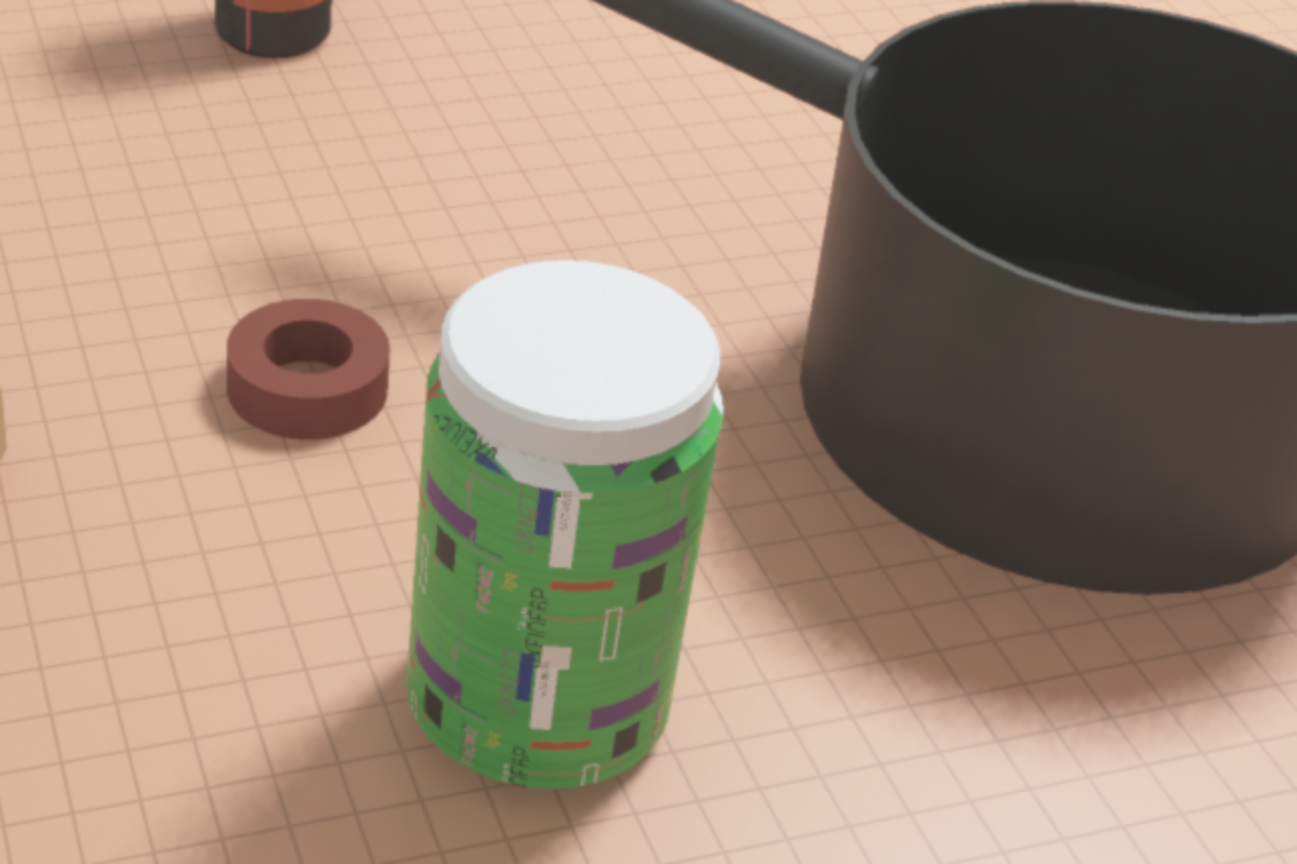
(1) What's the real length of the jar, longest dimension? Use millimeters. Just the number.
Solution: 153
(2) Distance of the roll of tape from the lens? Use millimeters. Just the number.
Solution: 747
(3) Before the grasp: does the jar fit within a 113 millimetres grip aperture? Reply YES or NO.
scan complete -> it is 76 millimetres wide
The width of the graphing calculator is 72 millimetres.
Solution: YES
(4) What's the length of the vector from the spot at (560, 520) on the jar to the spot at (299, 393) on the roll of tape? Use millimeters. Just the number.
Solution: 198
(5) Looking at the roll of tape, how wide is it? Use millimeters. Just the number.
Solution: 55
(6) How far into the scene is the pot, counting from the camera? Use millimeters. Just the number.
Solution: 824
